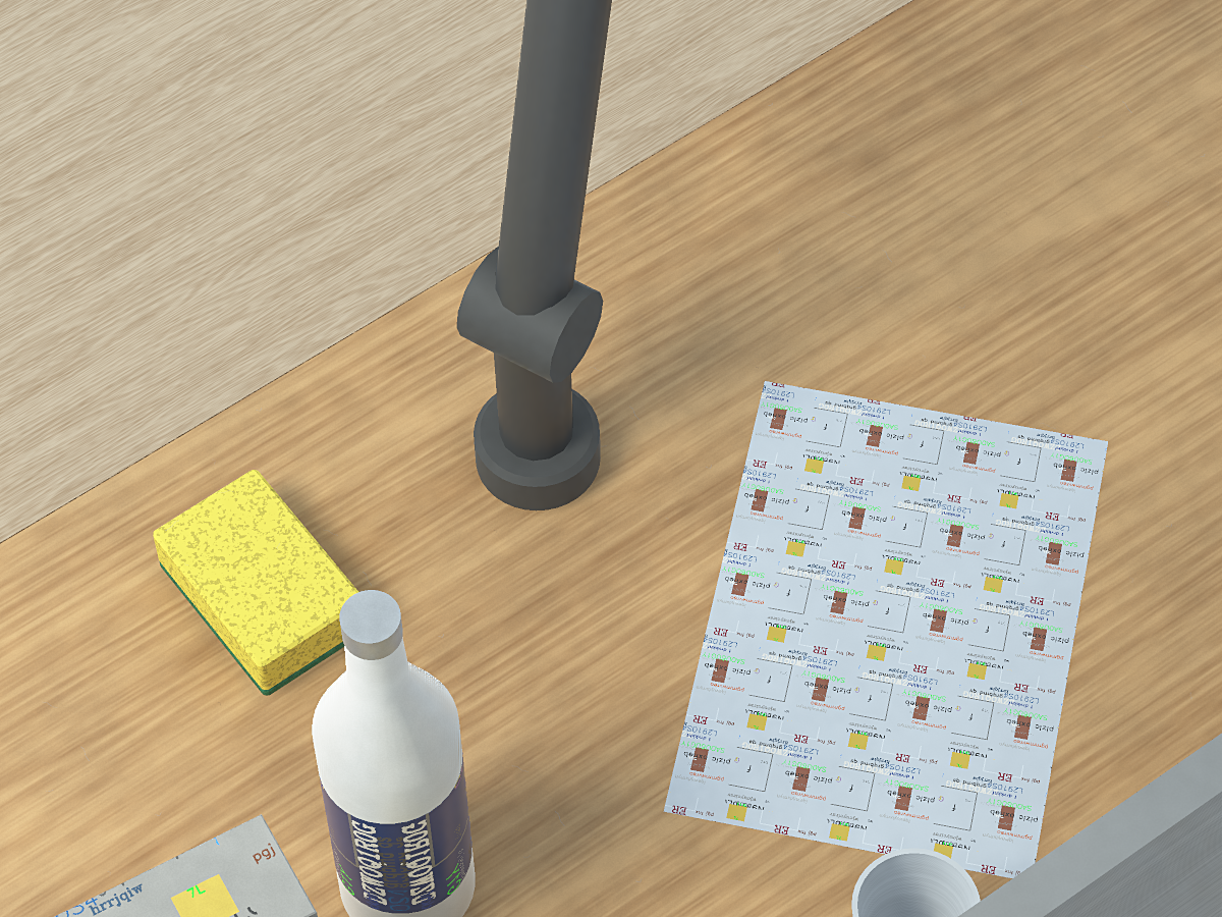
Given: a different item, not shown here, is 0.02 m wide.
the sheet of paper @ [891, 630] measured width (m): 0.21
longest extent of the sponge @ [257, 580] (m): 0.12
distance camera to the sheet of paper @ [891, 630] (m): 2.1
